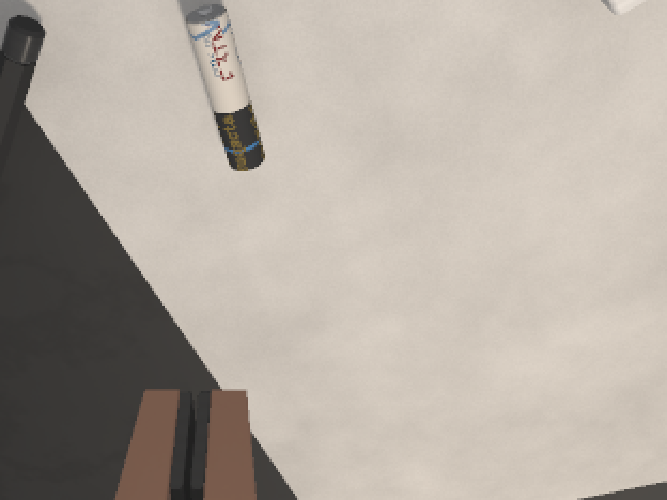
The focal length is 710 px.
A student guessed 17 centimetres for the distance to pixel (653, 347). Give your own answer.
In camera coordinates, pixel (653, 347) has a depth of 27.6 centimetres.
